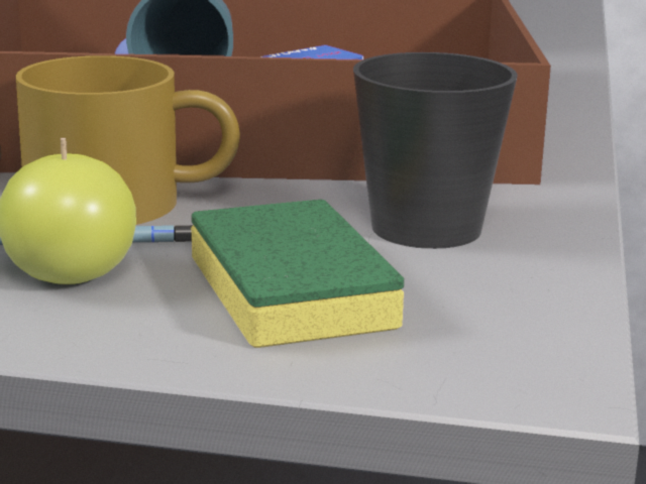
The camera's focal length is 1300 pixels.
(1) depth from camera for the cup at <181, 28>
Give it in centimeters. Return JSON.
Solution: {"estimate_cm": 92.7}
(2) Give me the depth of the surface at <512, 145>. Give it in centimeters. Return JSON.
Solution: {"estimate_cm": 79}
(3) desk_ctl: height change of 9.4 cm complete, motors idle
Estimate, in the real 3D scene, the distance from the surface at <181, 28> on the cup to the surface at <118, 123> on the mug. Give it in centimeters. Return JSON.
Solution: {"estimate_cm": 24.9}
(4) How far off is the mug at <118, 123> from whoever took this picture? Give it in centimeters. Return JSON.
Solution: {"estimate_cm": 69.5}
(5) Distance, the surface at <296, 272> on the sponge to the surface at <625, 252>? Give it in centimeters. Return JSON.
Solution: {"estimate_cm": 162.6}
